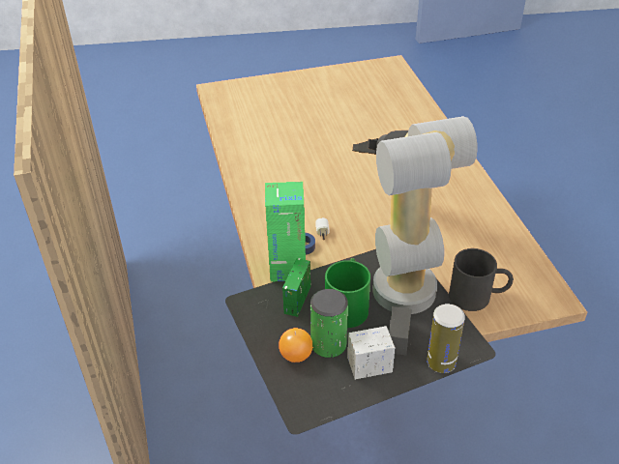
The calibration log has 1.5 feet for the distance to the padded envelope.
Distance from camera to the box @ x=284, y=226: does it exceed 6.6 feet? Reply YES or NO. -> NO
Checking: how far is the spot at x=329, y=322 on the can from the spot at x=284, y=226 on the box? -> 0.7 feet
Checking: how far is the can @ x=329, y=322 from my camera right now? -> 4.3 feet
